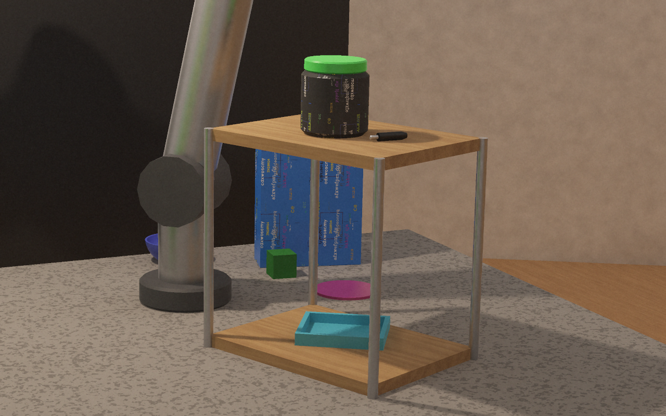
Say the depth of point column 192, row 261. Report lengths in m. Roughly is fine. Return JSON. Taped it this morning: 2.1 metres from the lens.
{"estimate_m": 2.1}
